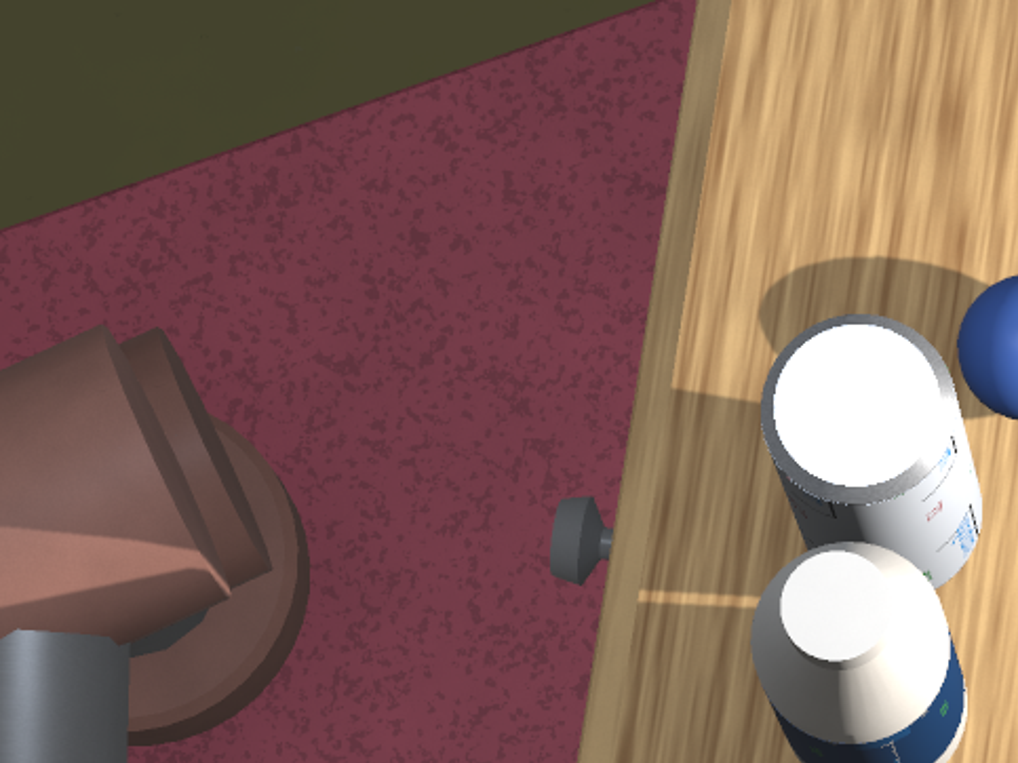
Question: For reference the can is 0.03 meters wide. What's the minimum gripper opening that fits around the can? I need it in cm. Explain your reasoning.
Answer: True span = 3.0 cm, as given
Answer: 3.0 cm
